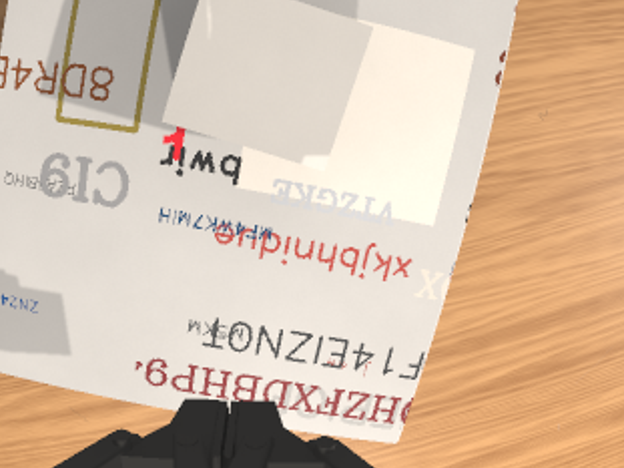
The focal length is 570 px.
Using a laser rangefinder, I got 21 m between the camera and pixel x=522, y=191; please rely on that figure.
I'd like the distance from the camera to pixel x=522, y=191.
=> Roughly 20.9 cm. The 21 m figure must have the wrong number or unit.
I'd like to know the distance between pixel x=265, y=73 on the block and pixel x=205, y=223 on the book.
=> 5.7 cm
